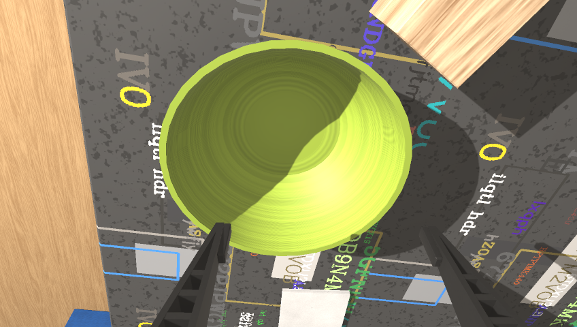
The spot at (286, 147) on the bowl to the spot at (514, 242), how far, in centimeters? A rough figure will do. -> 18
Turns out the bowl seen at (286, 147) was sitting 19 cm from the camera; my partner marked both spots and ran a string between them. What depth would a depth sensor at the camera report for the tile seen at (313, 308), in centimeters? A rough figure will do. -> 27
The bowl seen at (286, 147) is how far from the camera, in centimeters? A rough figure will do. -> 19
